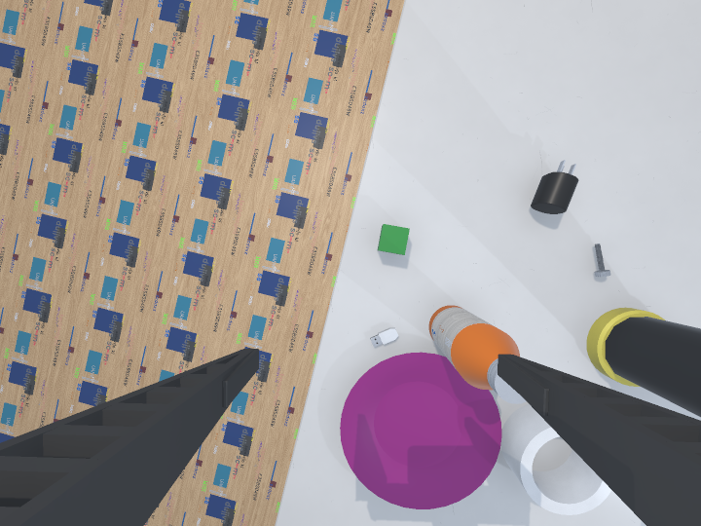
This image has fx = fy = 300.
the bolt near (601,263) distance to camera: 350mm.
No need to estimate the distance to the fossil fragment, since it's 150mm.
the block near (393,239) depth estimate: 340mm.
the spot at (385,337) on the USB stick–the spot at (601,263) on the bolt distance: 271mm.
